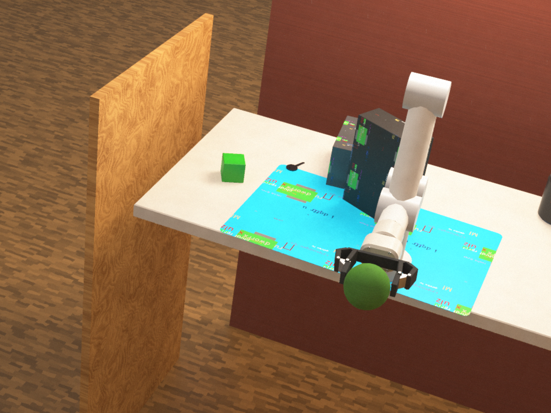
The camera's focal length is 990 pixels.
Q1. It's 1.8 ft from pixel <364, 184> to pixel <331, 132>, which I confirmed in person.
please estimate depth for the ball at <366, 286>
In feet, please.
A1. 4.8

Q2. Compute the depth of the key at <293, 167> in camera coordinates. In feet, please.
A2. 6.9

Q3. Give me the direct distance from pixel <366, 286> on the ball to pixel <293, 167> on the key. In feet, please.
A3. 2.2

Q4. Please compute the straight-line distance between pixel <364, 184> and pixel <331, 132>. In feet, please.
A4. 1.8

